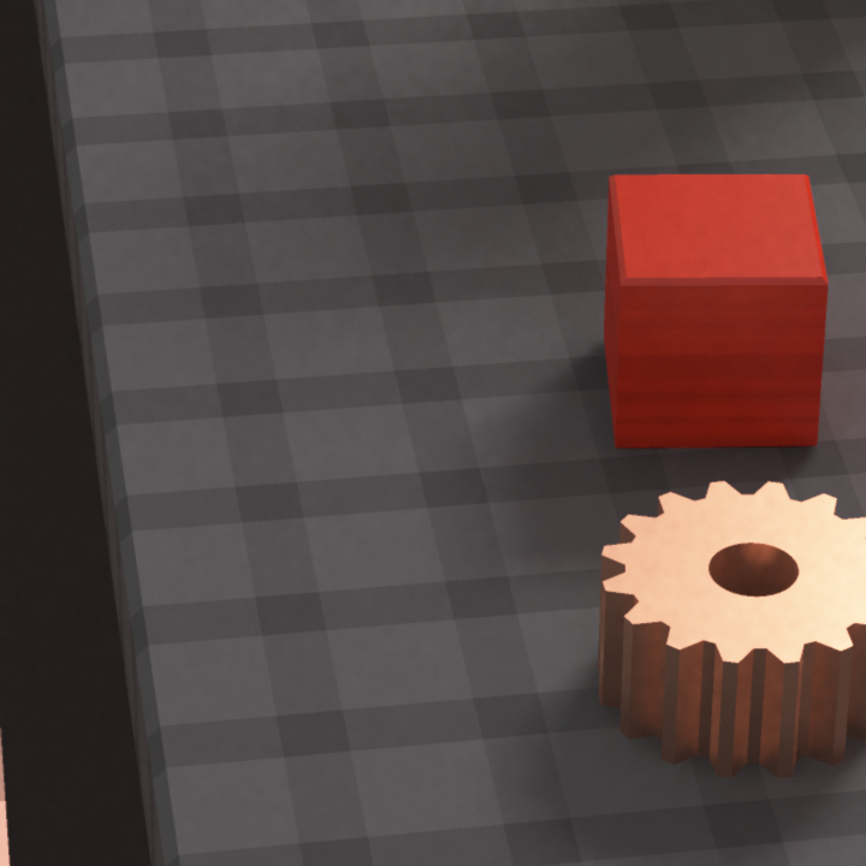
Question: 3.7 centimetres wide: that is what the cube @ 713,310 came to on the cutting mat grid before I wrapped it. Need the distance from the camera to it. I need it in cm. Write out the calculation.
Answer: Physical span = 3.7 cm (from the question)
Edges: (604, 311), (825, 311)
Span in the image = 825 - 604 = 221 px
Focal length ≈ 4280 px
Depth = focal length * physical span / span in the image = 4280 * 3.7 / 221 = 71.7 cm
